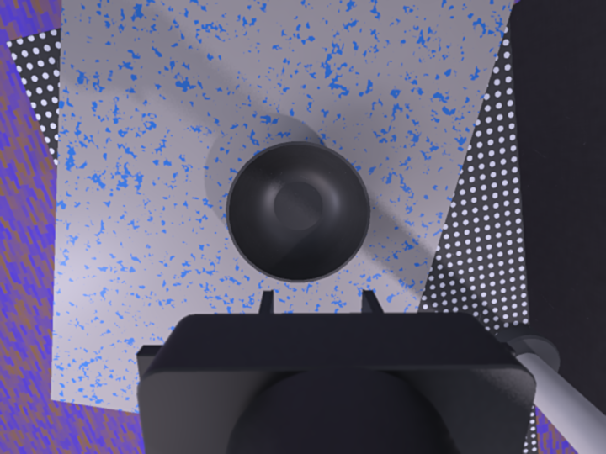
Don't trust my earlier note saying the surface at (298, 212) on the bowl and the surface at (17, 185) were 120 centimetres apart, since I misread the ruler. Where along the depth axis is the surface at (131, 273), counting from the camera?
Roughly 39.8 centimetres from the viewpoint.

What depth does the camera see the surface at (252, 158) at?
I'd estimate 31.1 centimetres.

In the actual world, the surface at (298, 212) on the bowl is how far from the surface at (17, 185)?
Straight line: 146.8 centimetres.

